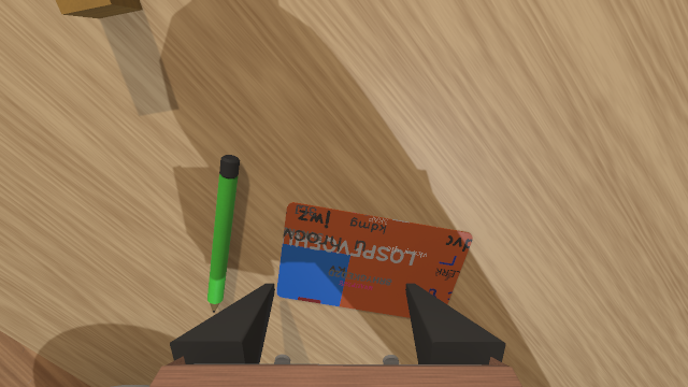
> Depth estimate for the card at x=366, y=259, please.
160 mm
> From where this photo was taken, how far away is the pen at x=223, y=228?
148 mm
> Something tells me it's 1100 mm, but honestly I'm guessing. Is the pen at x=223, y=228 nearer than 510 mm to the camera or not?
yes
